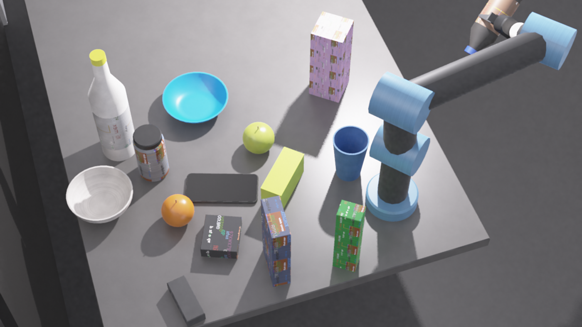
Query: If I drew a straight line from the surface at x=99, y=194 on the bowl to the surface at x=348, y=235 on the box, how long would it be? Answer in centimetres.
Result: 56 centimetres
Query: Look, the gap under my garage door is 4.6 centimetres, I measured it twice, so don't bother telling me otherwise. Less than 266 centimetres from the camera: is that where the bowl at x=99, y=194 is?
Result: yes
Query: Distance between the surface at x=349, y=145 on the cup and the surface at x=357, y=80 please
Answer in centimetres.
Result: 24 centimetres
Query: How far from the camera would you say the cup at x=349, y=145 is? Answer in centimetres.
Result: 200 centimetres
